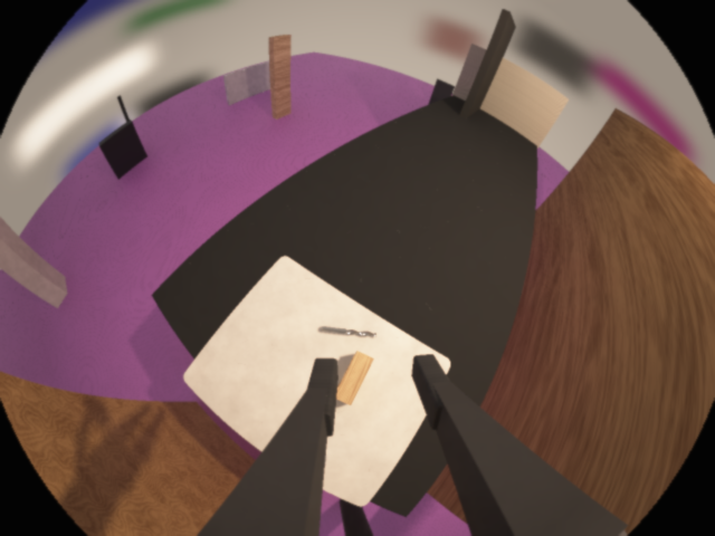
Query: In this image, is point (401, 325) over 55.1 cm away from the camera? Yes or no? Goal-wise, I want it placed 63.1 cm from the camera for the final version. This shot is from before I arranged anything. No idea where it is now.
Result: No.
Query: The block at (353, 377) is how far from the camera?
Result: 31.7 cm.
